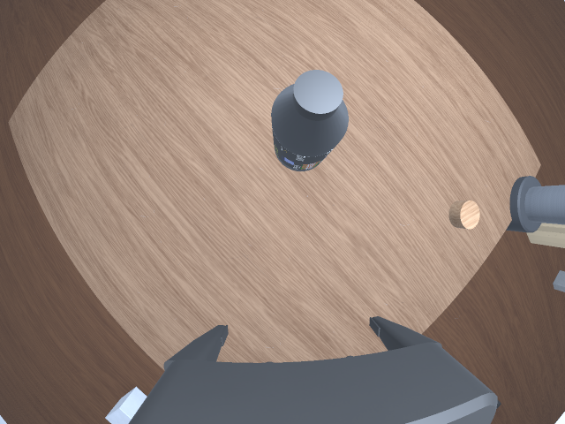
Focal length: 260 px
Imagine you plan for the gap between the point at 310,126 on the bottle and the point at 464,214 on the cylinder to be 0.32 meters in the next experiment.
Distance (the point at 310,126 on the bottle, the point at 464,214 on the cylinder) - 0.236 meters
